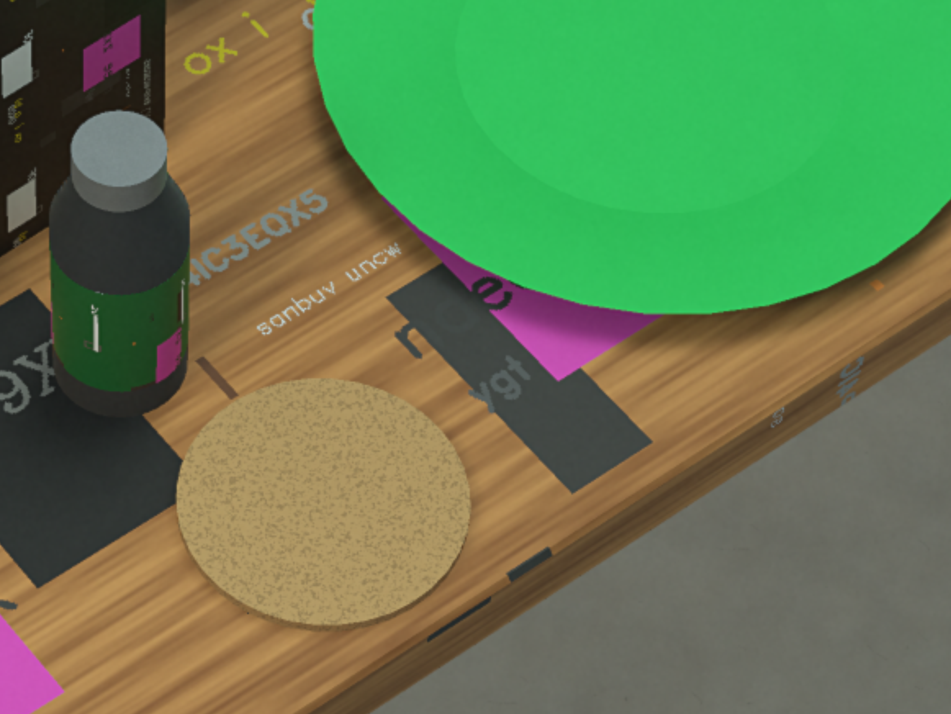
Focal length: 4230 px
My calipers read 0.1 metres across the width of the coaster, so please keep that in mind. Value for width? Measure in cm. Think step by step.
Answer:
Real span ≈ 10.0 cm (given)
Answer: 10.0 cm
